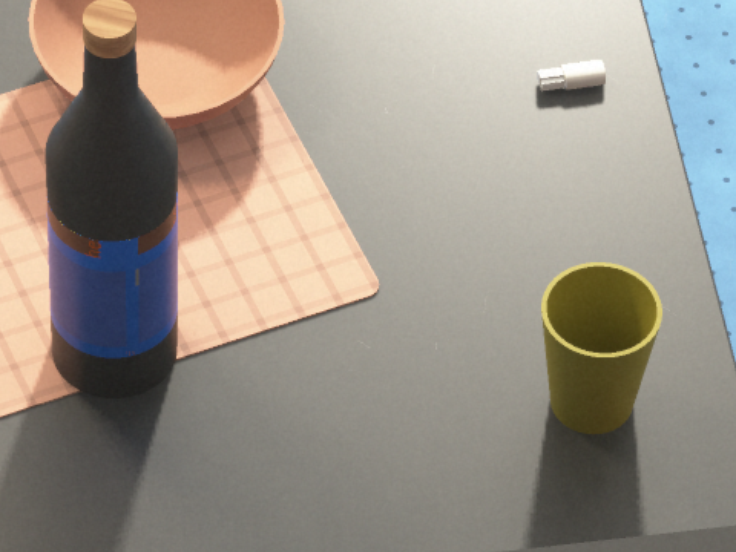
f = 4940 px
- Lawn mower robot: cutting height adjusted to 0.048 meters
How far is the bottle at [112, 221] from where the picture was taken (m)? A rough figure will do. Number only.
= 2.8
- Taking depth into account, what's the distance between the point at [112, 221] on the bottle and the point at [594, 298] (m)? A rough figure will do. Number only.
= 0.3
